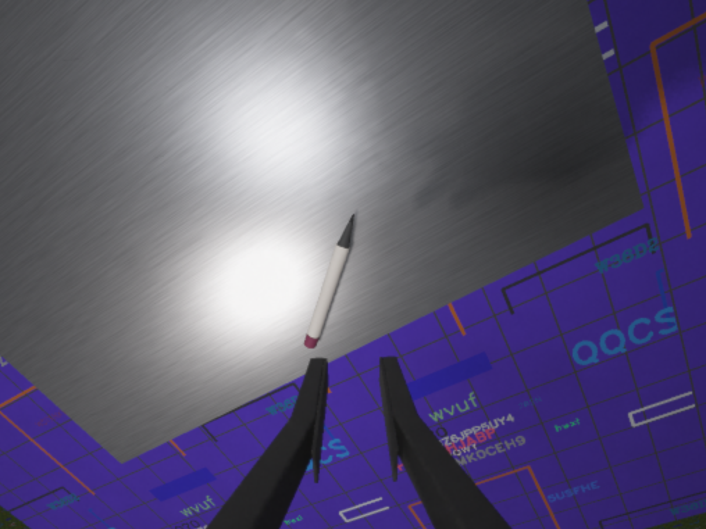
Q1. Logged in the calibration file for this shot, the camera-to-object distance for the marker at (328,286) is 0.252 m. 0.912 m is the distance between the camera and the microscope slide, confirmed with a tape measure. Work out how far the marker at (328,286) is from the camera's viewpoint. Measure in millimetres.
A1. 252 mm

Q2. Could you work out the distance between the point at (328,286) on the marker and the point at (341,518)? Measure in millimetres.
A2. 364 mm

